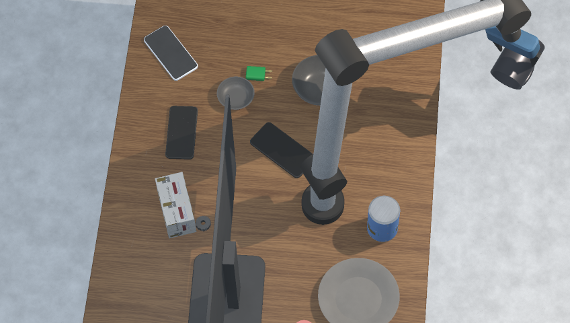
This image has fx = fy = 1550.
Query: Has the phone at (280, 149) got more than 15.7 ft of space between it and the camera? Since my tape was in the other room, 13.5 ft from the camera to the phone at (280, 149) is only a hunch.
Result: No.
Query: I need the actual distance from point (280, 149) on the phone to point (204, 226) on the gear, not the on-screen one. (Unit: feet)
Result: 0.9
